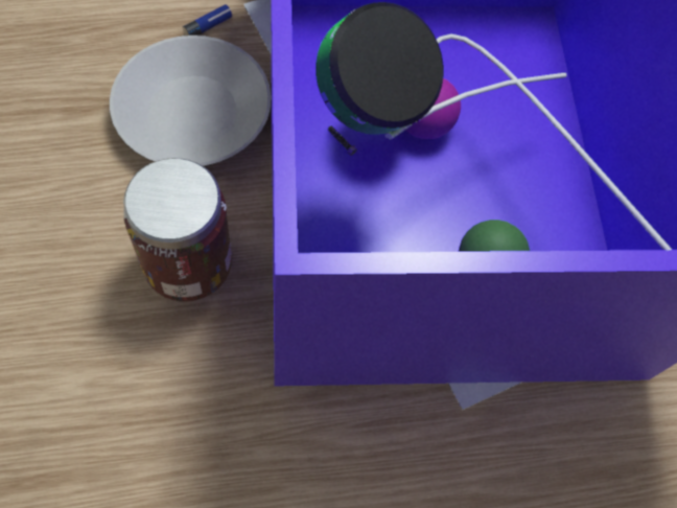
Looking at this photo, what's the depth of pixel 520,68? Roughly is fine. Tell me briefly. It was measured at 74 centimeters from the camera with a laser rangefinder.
Based on your figure, 74 centimeters.

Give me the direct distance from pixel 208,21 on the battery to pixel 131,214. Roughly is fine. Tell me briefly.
29 centimeters

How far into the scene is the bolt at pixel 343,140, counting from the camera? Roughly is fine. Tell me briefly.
68 centimeters from the camera.

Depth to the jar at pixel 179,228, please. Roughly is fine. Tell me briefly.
The camera is 52 centimeters from the jar at pixel 179,228.

